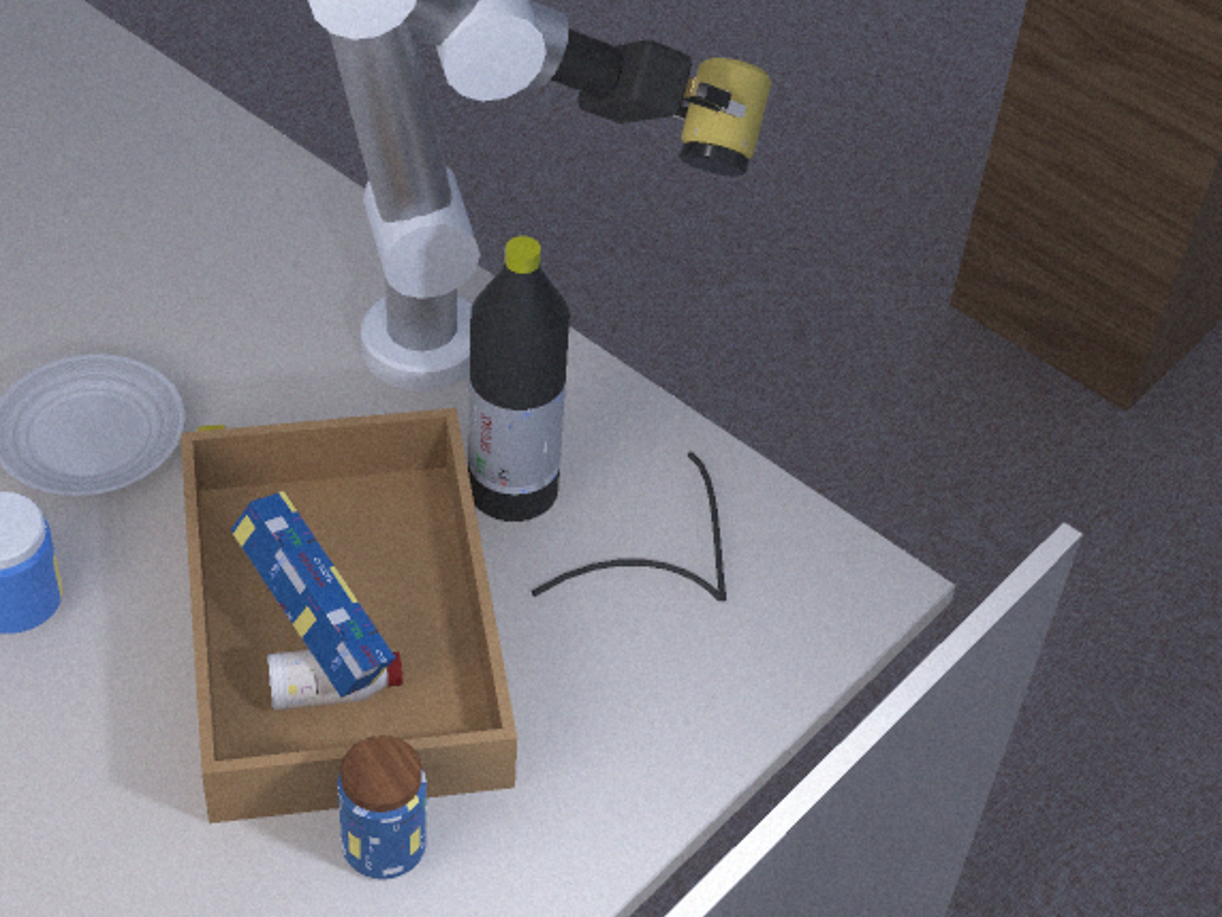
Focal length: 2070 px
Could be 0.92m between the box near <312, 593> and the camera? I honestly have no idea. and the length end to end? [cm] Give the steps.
Distance from the camera ≈ 176.6 cm
Edge pixels: (252, 504), (372, 683)
Apparent size = √((372 - 252)² + (683 - 504)²) = 216 px
Actual size = distance from the camera × apparent size / focal length = 176.6 × 216 / 2070 = 18.4 cm
